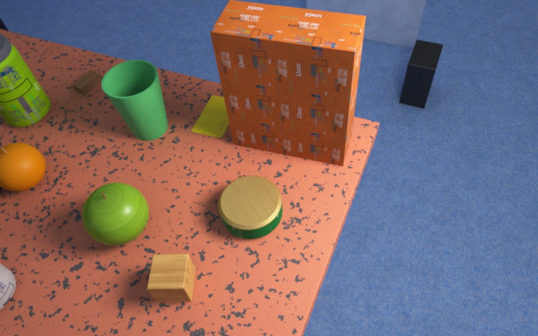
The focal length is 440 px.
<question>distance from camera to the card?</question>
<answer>Roughly 72.7 cm.</answer>
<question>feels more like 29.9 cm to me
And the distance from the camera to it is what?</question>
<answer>Roughly 72.7 cm from the viewpoint.</answer>
